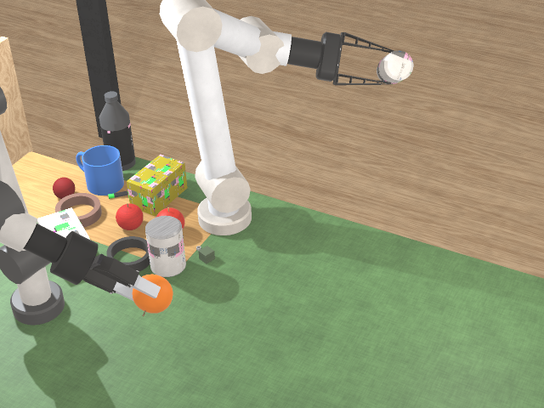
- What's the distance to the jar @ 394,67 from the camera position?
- 196 centimeters
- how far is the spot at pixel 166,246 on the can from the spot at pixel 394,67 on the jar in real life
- 61 centimeters
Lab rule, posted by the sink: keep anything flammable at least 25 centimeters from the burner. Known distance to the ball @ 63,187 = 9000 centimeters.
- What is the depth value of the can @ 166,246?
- 185 centimeters
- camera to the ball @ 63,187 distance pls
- It looks closer to 209 centimeters, so I'd double-check that 9000 centimeters.
